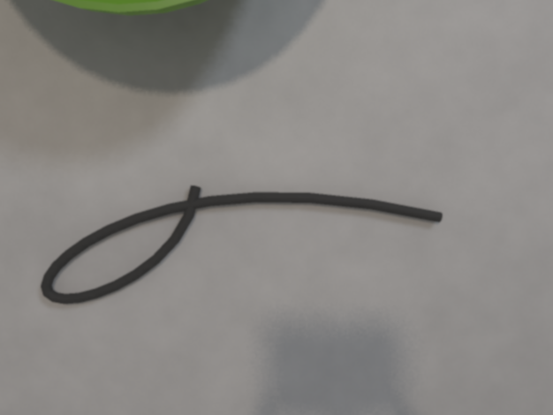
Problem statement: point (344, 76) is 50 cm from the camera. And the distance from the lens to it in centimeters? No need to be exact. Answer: 50 cm
